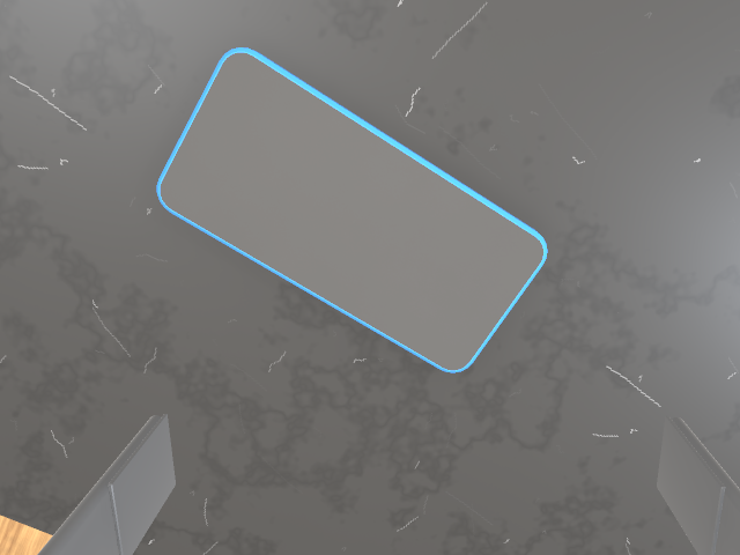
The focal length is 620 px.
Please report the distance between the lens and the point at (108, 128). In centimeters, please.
about 27.1 cm
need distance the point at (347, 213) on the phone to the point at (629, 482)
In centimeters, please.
about 19.6 cm
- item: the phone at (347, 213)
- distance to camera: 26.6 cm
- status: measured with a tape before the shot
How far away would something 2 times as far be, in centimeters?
53.2 cm
